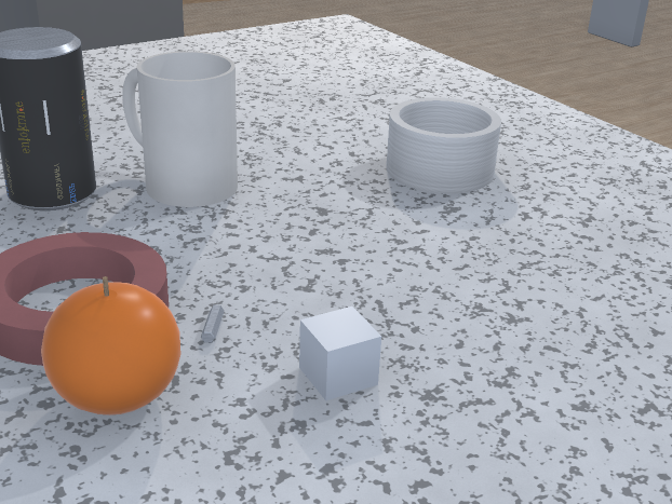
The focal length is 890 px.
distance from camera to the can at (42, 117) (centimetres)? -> 62.2 cm
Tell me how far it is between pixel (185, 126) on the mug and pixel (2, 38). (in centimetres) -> 14 cm
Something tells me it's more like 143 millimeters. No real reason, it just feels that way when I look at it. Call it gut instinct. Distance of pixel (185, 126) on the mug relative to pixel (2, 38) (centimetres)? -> 14 cm
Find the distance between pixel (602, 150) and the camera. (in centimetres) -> 80.2 cm
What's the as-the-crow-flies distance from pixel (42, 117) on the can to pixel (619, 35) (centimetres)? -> 314.3 cm
